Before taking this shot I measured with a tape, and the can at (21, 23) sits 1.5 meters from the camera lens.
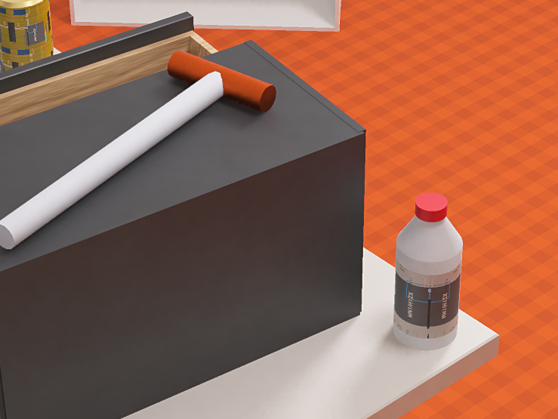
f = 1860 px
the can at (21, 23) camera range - 1.5 meters.
